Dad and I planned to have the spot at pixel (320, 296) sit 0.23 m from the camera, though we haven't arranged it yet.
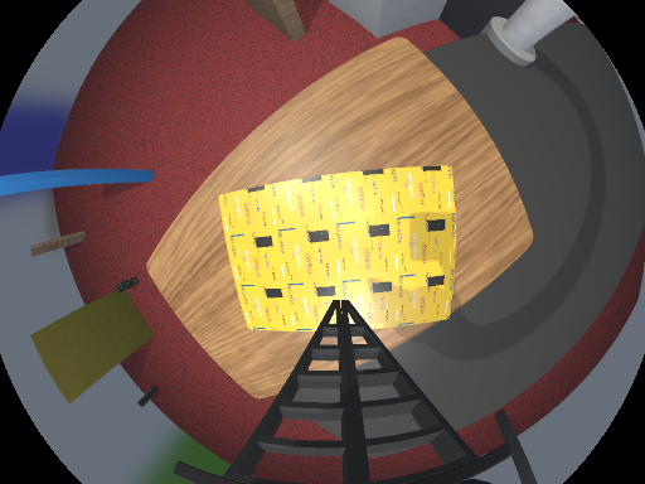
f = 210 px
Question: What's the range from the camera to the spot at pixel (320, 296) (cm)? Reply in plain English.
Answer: It's 20.9 centimeters away.

